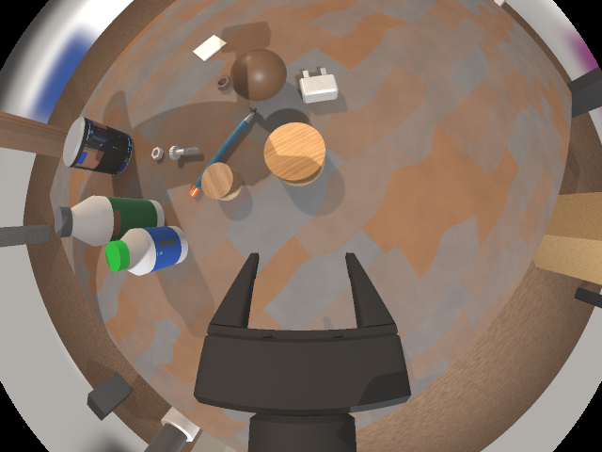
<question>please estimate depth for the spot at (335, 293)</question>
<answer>The spot at (335, 293) sits 23.2 cm from the camera.</answer>
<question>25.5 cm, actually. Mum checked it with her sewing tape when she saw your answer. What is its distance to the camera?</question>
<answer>The z-distance from the camera to the spot at (335, 293) is 25.5 cm.</answer>
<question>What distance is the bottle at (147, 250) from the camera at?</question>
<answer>The depth of the bottle at (147, 250) is 19.1 cm.</answer>
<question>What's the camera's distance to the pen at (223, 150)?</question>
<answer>Relative to the camera, the pen at (223, 150) sits at a depth of 25.1 cm.</answer>
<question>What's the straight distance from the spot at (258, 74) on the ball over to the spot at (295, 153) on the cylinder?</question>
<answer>Between the spot at (258, 74) on the ball and the spot at (295, 153) on the cylinder, the distance is 10.4 cm.</answer>
